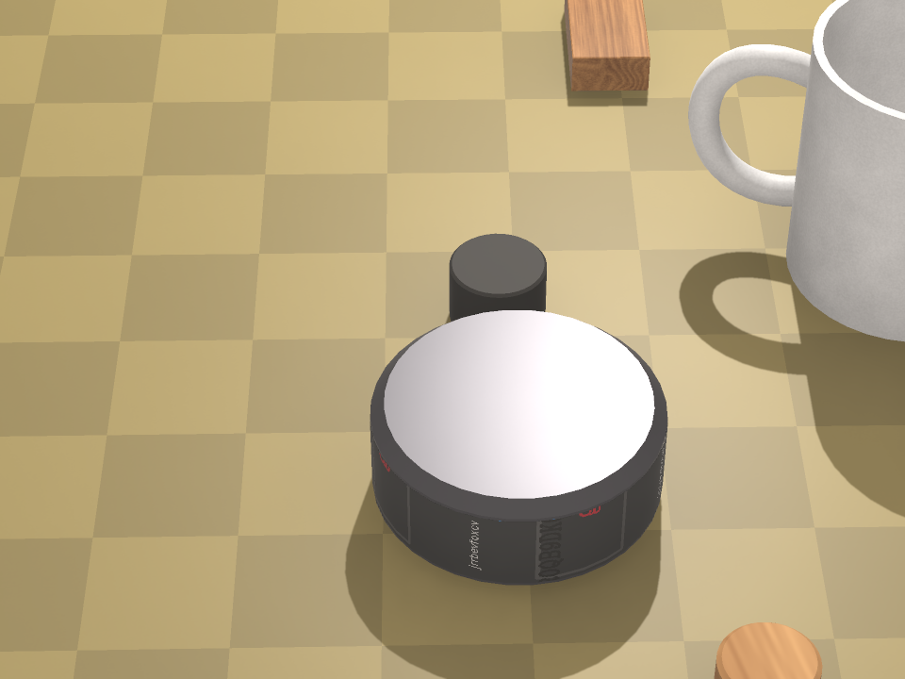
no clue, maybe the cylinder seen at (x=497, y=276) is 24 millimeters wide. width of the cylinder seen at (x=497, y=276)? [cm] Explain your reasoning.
Depth: about 70.9 cm
Edges: (450, 278), (546, 276)
Span in pixels = sqrt((546 - 450)^2 + (278 - 276)^2) = 96 px
Focal length: about 2280 px
Physical span = depth * span in pixels / focal length = 70.9 * 96 / 2280 = 3.0 cm
